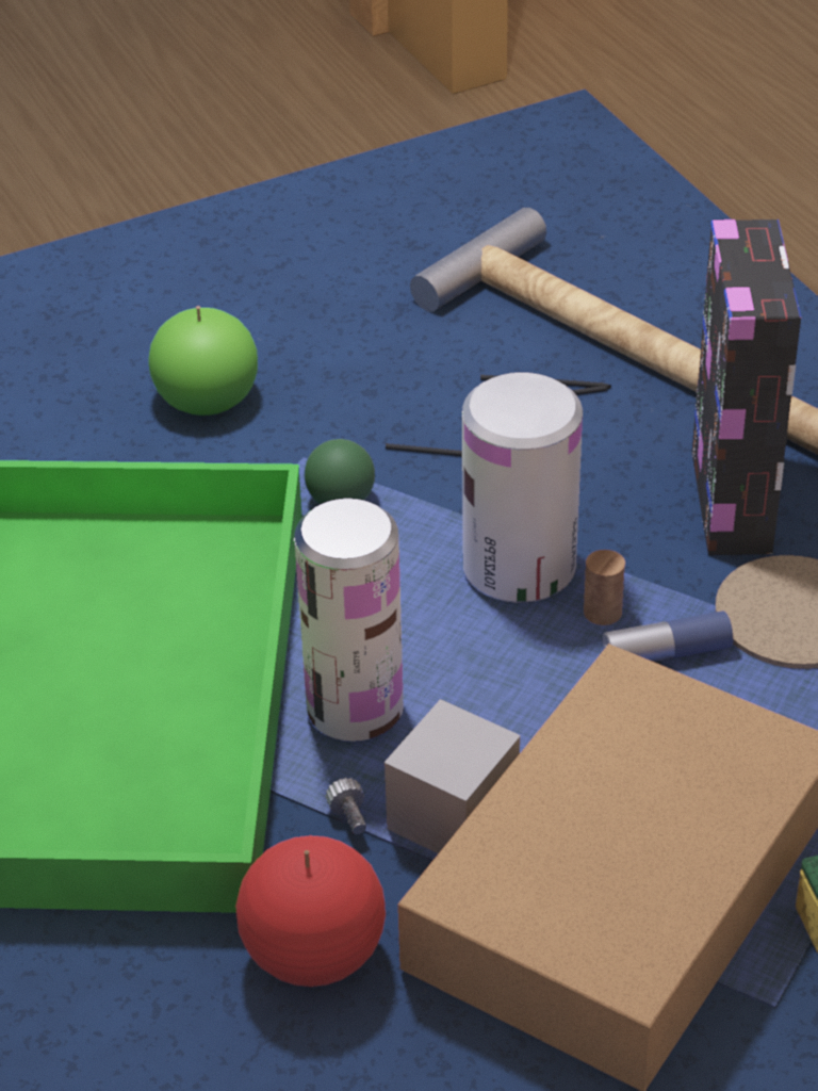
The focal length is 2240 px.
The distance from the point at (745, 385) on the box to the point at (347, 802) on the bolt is 319 mm.
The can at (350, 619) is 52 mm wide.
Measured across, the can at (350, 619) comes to 52 mm.
